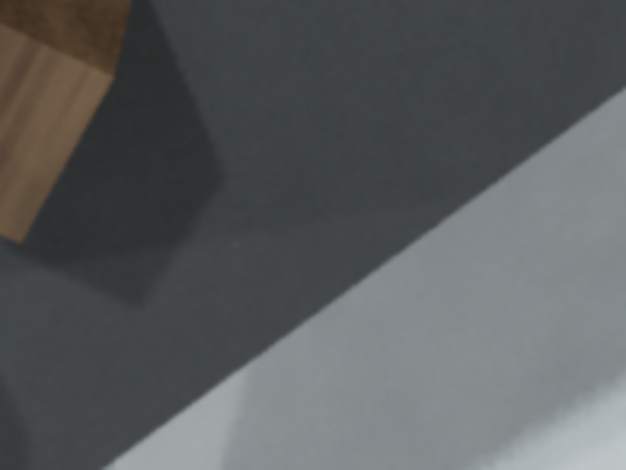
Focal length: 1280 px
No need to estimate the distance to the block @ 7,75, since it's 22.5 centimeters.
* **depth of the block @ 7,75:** 22.5 centimeters
